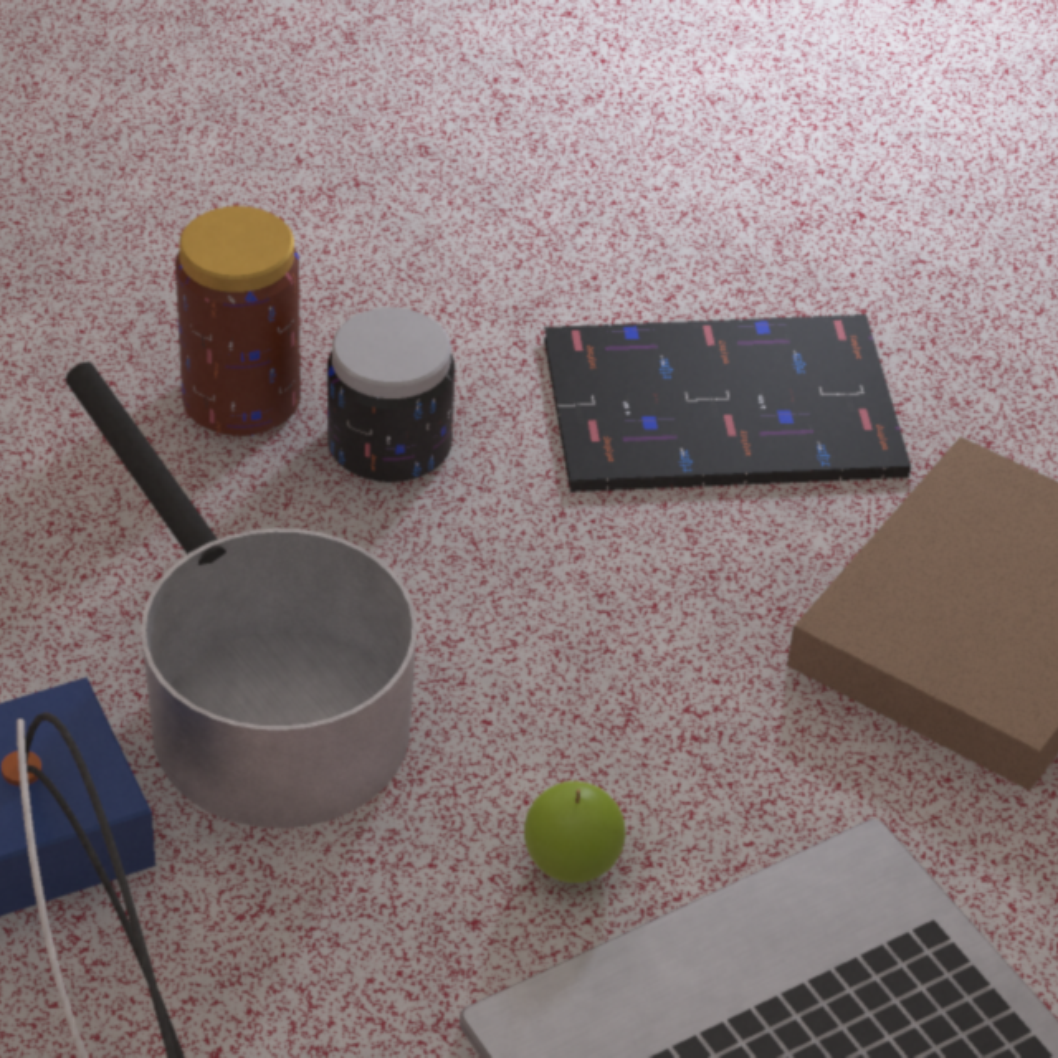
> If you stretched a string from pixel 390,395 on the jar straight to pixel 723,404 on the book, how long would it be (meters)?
~0.26 m
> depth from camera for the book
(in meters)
~2.02 m
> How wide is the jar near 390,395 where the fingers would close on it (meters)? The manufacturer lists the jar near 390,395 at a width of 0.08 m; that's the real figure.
0.08 m
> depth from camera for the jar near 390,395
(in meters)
~1.79 m
